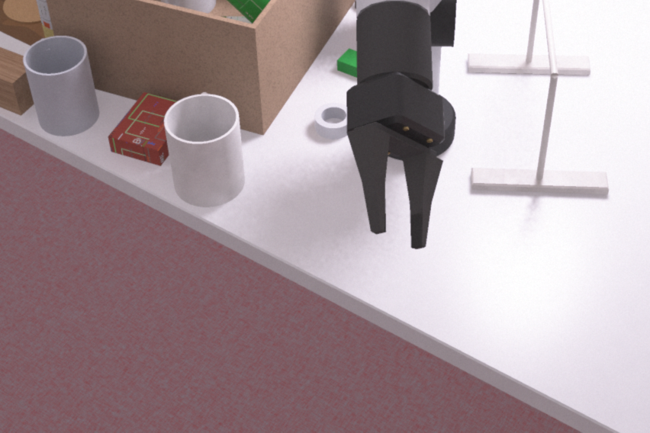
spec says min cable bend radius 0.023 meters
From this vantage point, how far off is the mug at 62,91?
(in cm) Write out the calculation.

Actual span: about 12.9 cm
Endpoints: (50, 36), (72, 135)
Span in the image = sqrt((72 - 50)^2 + (135 - 36)^2) = 101 px
Focal length: about 1160 px
Depth = focal length * actual span / span in the image = 1160 * 12.9 / 101 = 148.2 cm
